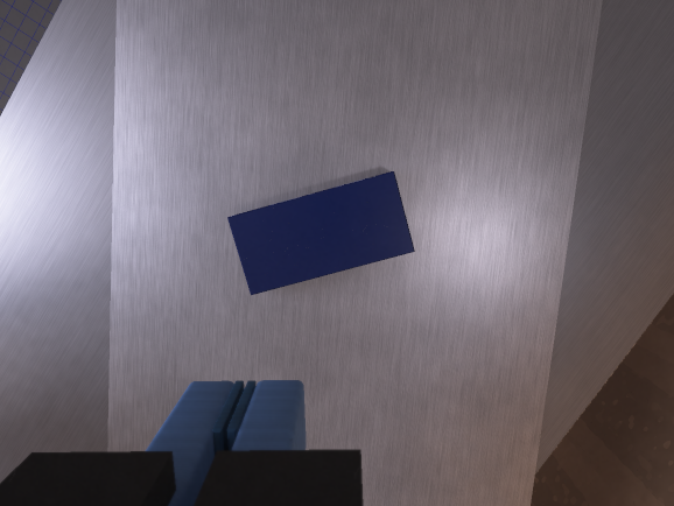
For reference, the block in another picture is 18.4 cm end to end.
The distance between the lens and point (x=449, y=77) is 36.8 cm.
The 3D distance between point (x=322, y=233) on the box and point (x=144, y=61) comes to 18.4 cm.
